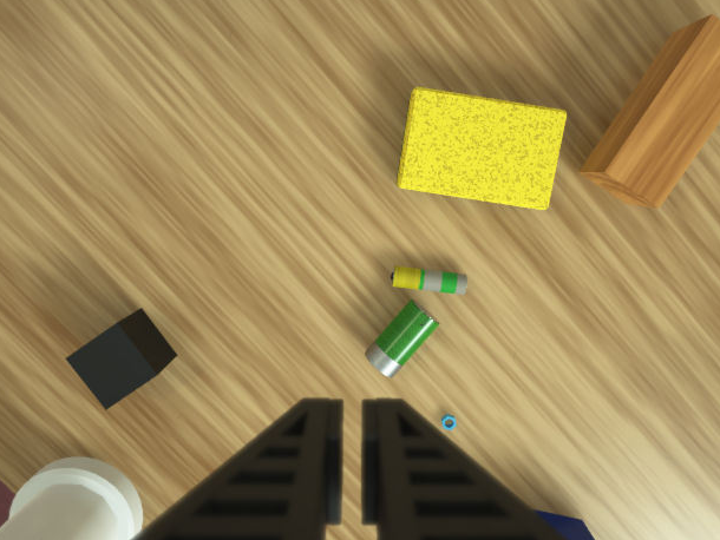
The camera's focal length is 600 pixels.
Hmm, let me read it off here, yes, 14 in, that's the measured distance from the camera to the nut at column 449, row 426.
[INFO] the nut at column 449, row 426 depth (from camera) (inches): 14
